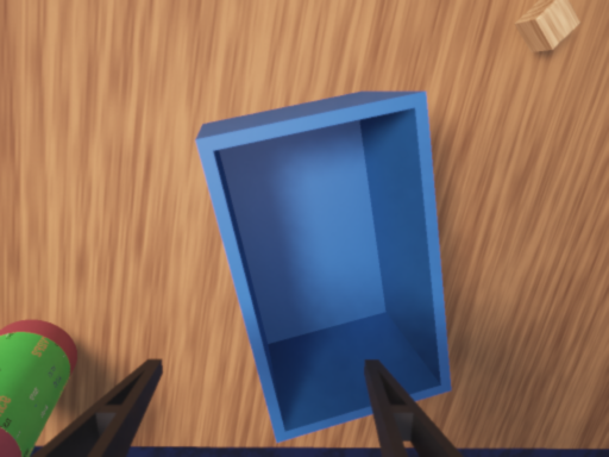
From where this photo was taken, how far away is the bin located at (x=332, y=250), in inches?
11.2

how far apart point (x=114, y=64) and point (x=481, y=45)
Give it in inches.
8.4

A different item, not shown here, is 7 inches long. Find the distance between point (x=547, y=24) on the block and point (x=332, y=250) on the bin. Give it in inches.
7.2

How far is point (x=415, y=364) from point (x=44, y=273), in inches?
8.9

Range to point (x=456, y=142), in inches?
11

